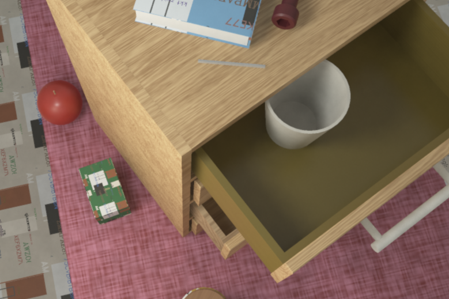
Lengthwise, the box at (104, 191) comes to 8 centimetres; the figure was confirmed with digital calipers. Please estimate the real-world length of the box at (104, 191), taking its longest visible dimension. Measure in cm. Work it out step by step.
Real size = 8.0 cm (given)
There's nothing to calculate: the length is 8.0 cm.
